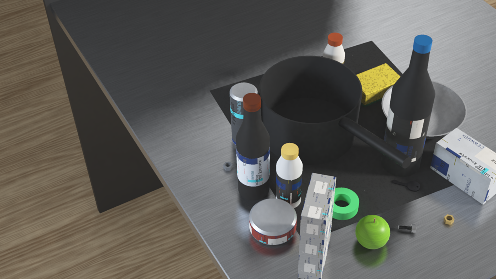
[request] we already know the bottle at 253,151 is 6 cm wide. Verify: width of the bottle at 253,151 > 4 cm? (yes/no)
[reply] yes
